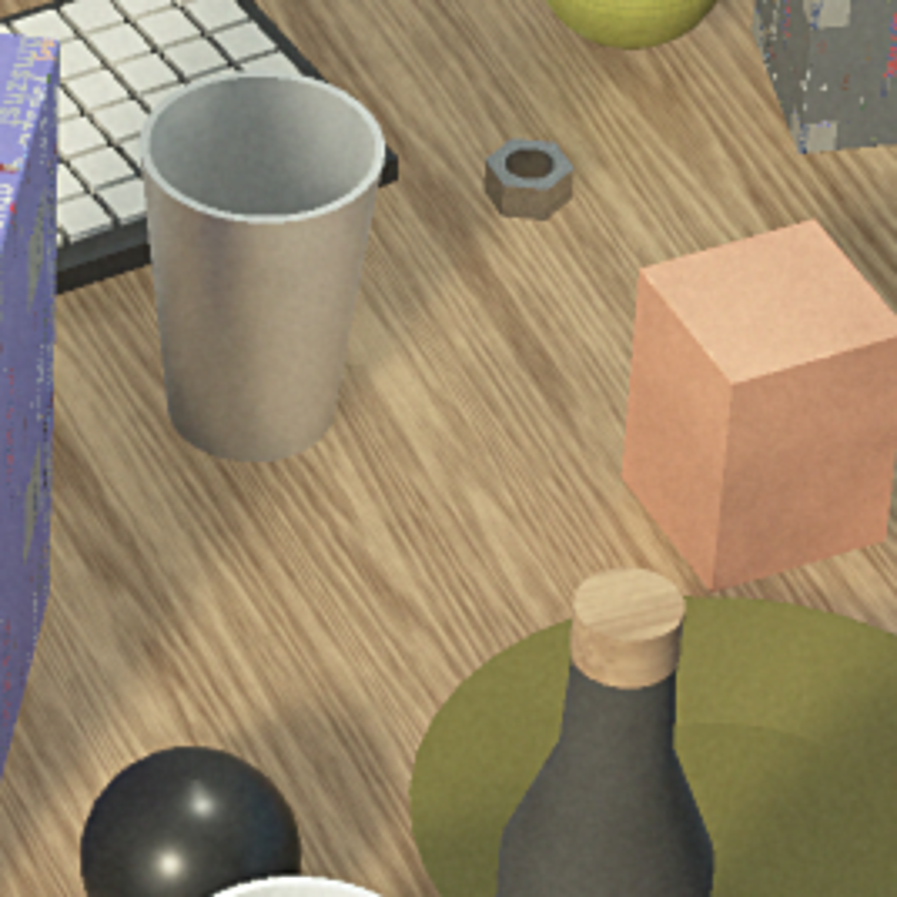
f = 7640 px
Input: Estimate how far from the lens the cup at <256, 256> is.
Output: approximately 7.9 feet
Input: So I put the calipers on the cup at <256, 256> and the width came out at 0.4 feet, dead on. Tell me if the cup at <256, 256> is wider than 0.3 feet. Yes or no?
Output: yes
